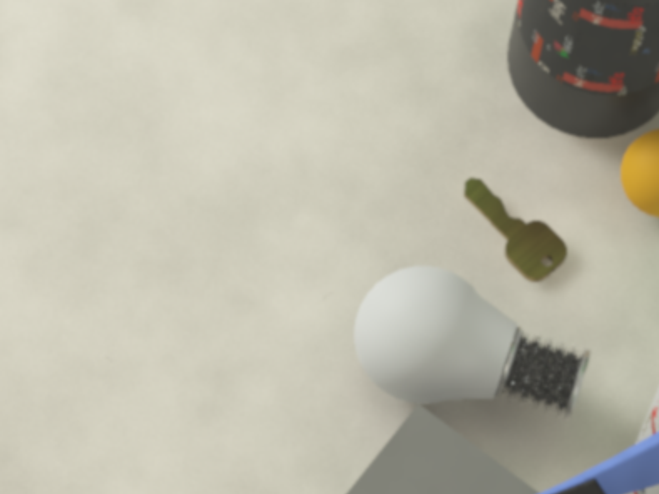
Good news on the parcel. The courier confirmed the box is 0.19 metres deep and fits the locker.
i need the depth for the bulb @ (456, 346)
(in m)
1.21 metres
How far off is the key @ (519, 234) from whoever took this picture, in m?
1.27 metres
